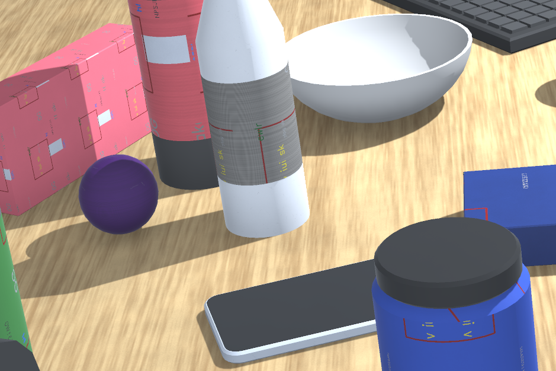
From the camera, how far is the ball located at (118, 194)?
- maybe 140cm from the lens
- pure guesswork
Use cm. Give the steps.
Physical size ≈ 5.5 cm
Endpoints: (79, 194), (157, 194)
Size in pixels = 157 - 79 = 78 px
Focal length ≈ 1560 px
Depth = focal length · physical size / size in pixels = 1560 · 5.5 / 78 = 110.0 cm
